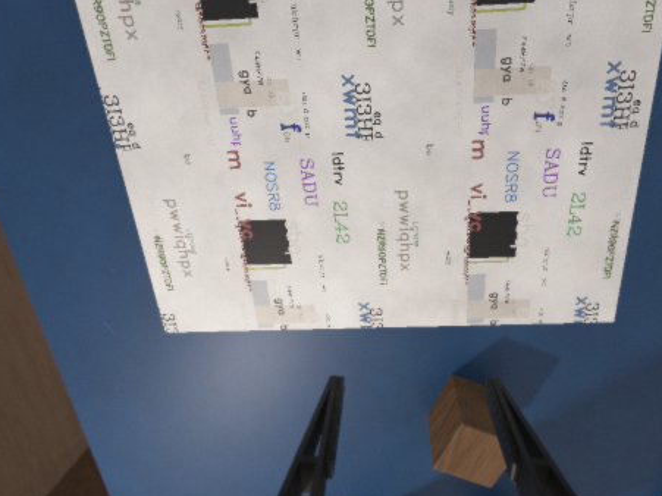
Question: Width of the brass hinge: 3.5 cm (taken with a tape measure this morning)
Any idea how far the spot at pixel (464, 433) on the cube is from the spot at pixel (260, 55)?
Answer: 24.3 cm

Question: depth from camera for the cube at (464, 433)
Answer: 21.8 cm

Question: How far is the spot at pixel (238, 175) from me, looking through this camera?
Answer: 21.8 cm

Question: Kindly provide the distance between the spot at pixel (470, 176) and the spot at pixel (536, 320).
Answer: 10.7 cm

